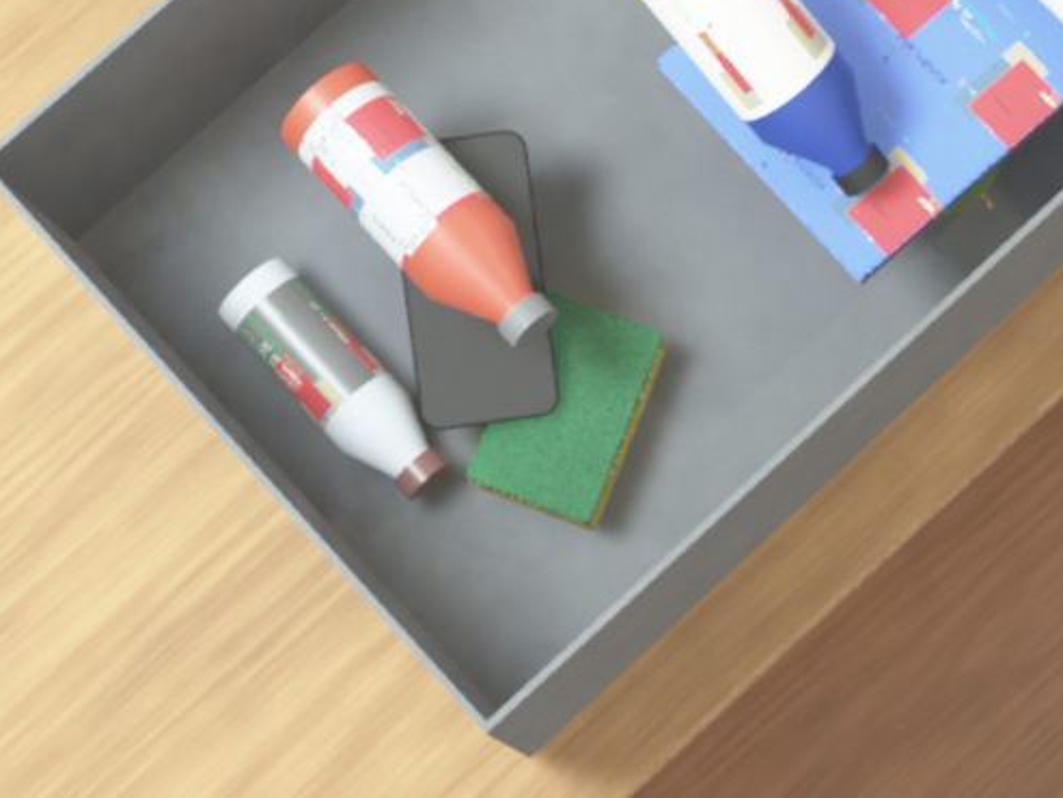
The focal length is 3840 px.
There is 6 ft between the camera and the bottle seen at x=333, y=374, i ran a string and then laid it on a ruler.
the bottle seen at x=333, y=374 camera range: 6 ft
